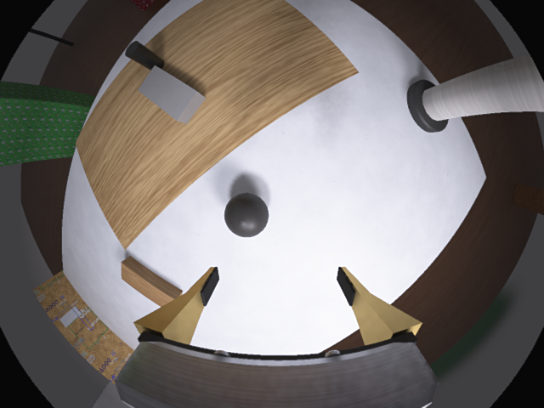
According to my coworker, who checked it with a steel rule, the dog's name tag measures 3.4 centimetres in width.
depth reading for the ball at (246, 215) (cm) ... 20.5
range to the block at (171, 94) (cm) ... 20
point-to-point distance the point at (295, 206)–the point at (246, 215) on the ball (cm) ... 8
